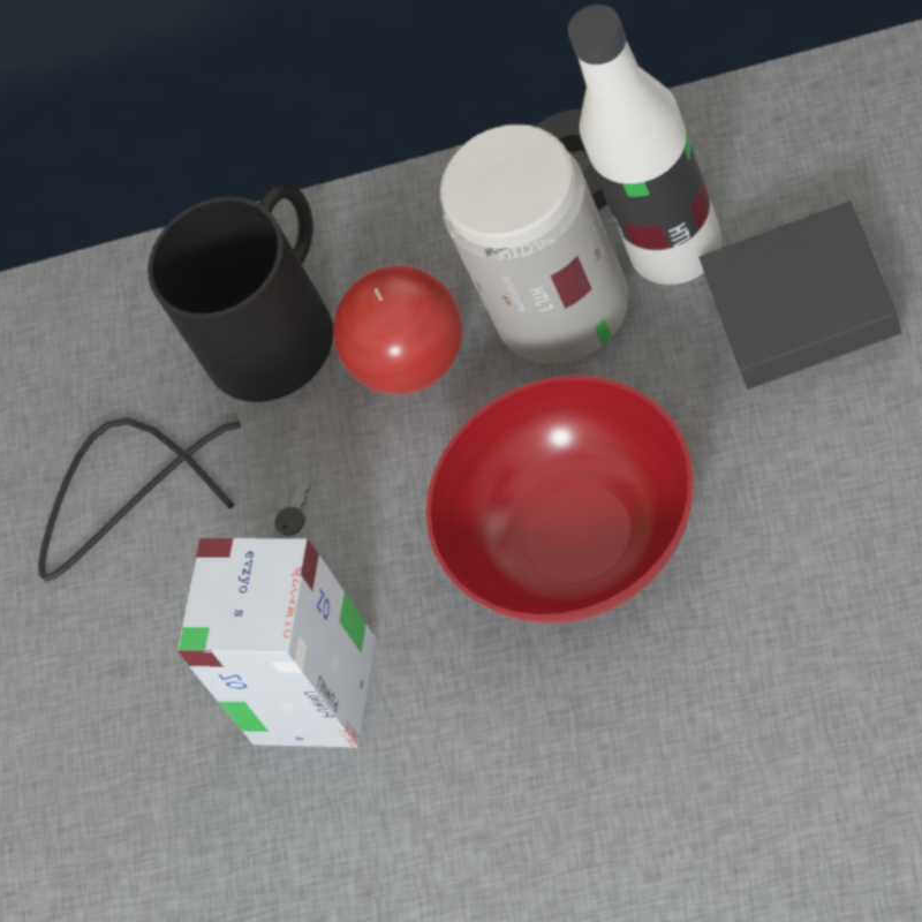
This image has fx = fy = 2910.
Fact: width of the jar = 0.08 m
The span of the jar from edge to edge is 0.08 m.
